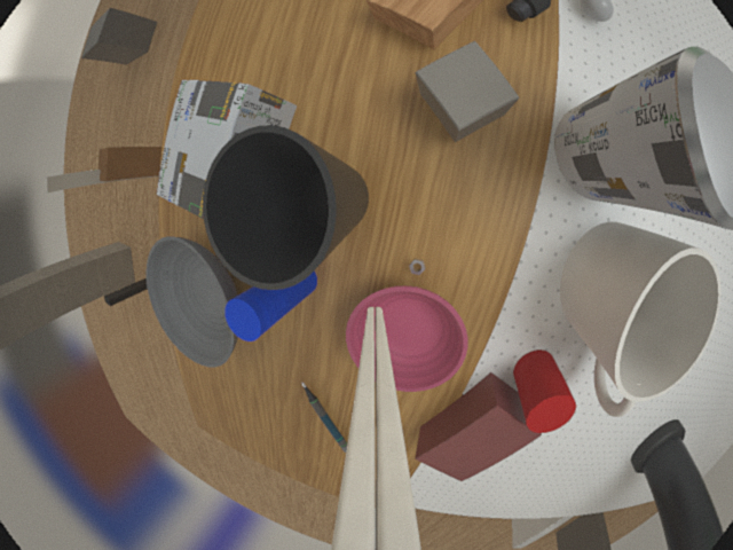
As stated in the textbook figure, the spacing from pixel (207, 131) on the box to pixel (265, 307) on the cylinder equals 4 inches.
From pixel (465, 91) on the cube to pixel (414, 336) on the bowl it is 5.8 inches.
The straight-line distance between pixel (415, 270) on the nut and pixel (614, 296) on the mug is 4.4 inches.
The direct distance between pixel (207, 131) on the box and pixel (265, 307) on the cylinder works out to 4 inches.
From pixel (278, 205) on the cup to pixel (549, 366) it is 7.6 inches.
